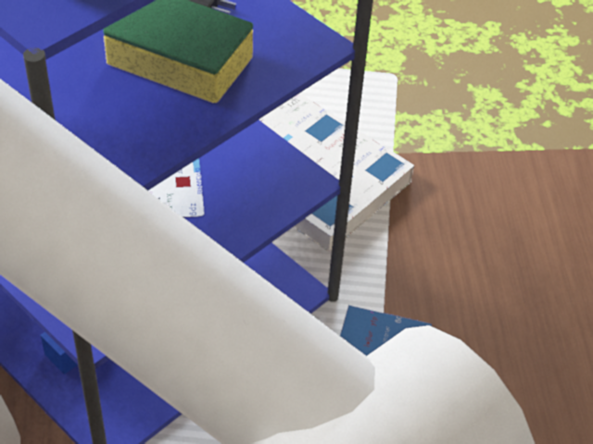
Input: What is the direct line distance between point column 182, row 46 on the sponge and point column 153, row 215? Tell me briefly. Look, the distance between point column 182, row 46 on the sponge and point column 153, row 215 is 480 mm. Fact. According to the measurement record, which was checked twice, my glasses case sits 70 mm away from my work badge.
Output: Straight line: 480 mm.
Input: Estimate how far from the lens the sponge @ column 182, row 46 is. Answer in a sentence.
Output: The depth is 1072 mm.
